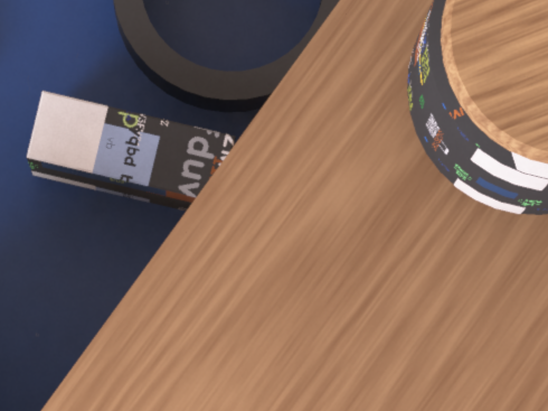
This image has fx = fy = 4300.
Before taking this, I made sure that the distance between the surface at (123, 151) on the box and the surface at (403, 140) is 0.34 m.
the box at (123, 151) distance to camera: 1.5 m
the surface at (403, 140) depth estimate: 1.18 m
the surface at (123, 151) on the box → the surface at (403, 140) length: 0.34 m
